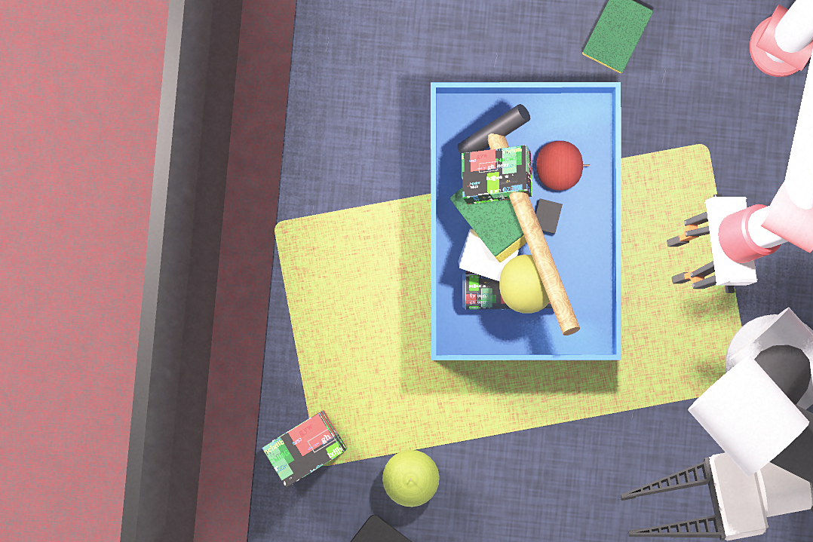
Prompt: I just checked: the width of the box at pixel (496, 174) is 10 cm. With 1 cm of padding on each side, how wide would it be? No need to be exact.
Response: 12 cm.

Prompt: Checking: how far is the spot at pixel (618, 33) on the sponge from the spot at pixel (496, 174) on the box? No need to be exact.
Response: 29 cm.

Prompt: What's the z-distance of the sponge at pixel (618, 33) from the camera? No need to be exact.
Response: 507 cm.

